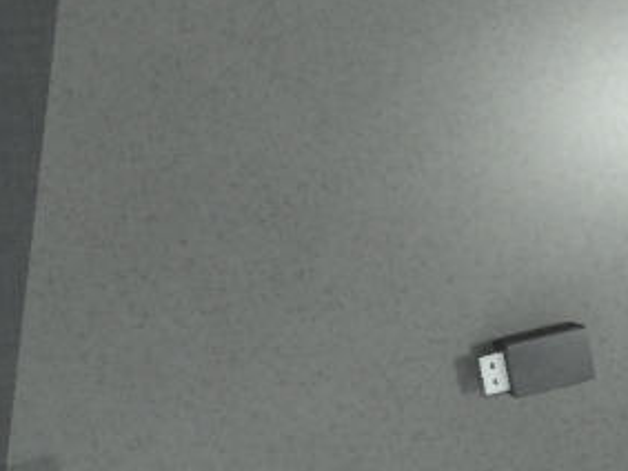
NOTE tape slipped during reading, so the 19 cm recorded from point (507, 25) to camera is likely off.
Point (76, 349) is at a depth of 21.9 cm.
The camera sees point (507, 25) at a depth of 24.5 cm.
